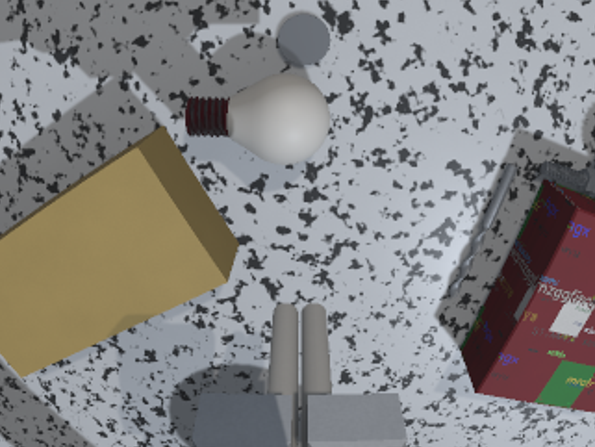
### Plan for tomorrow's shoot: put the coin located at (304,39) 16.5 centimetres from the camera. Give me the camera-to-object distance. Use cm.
approx. 16.8 centimetres

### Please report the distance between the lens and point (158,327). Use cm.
approx. 22.2 centimetres

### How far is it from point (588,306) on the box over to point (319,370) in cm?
approx. 13.1 centimetres

